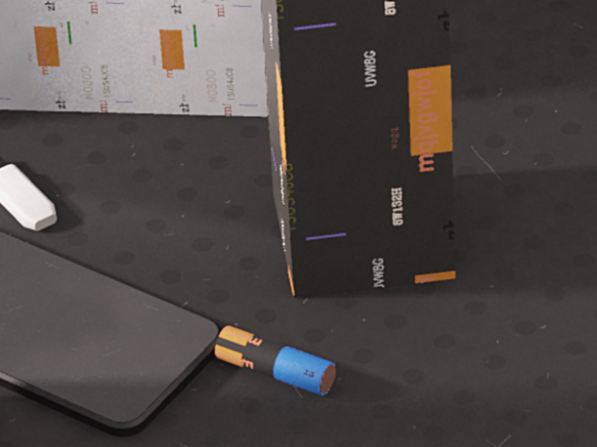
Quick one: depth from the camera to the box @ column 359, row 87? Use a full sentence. The range from the camera to the box @ column 359, row 87 is 1.6 metres.
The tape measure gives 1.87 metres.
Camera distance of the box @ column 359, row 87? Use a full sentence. Measured from the camera, the box @ column 359, row 87 is 1.87 metres away.
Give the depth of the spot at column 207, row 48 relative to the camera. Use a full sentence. The camera depth at the spot at column 207, row 48 is 2.03 metres.
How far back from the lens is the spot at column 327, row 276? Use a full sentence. Measured from the camera, the spot at column 327, row 276 is 1.95 metres away.
